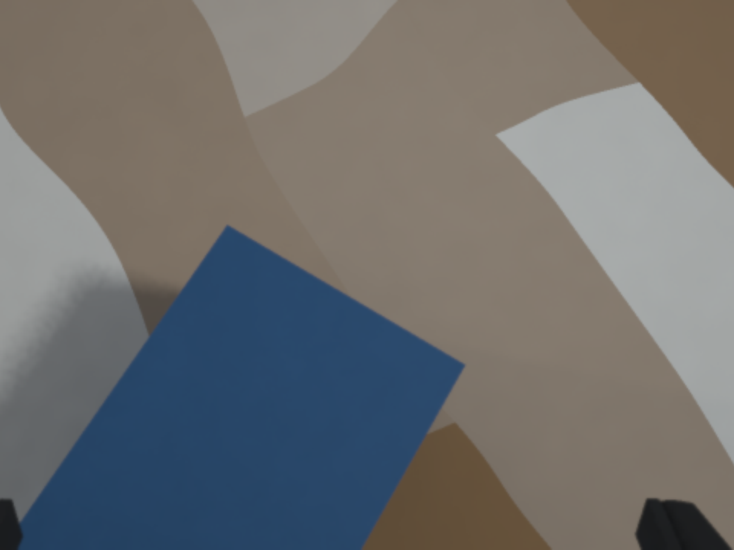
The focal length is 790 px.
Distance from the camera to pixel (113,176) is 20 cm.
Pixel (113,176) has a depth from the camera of 20 cm.
